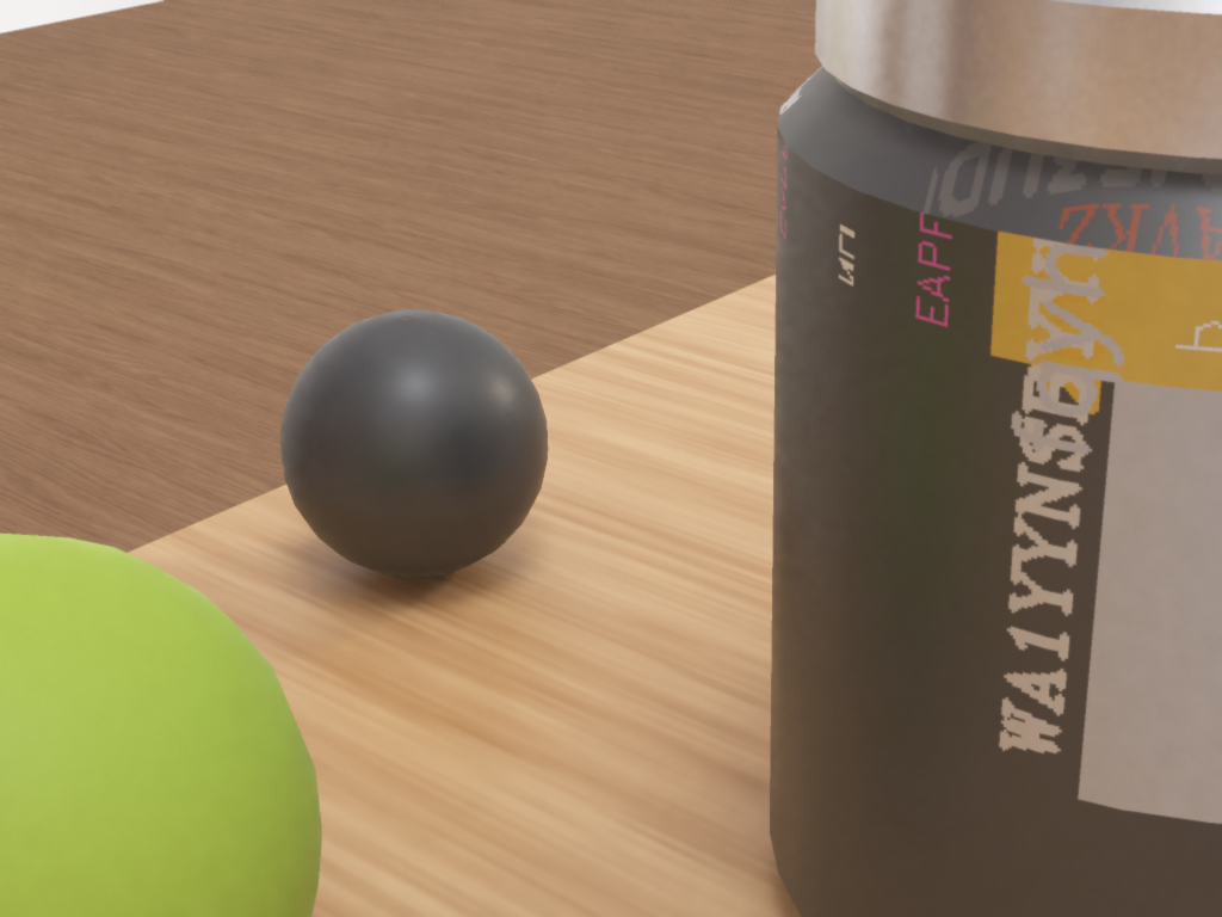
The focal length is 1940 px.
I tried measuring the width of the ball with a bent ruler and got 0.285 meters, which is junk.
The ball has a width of 0.039 meters.
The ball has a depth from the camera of 0.271 meters.
